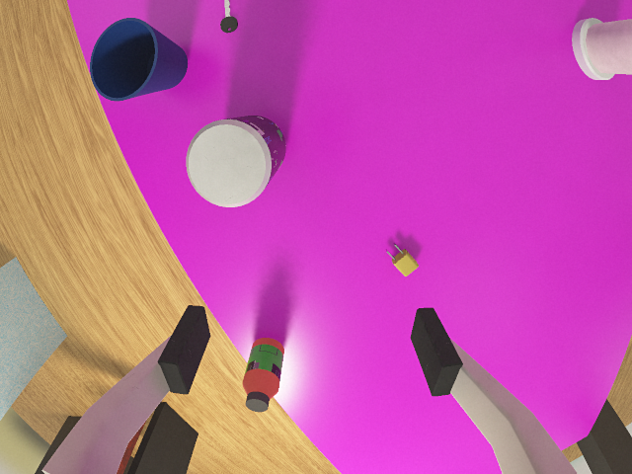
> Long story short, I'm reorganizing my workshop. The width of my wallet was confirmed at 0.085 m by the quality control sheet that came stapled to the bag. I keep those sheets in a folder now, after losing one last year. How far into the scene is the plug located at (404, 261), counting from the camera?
Approximately 0.377 m.
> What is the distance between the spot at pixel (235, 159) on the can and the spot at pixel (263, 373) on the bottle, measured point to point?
Approximately 0.283 m.
